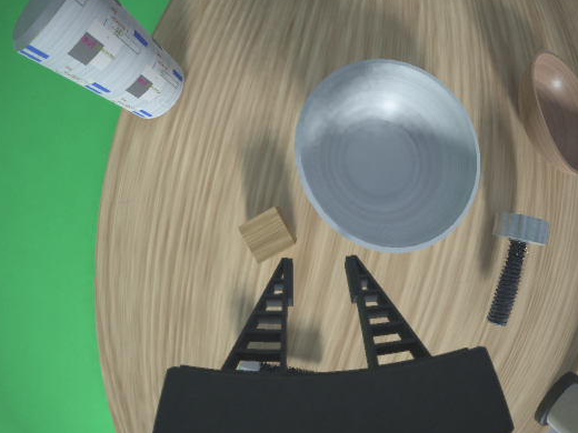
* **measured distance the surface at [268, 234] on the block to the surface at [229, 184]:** 52 millimeters
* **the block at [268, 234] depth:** 151 millimeters
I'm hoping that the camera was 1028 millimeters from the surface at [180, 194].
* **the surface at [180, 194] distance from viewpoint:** 181 millimeters
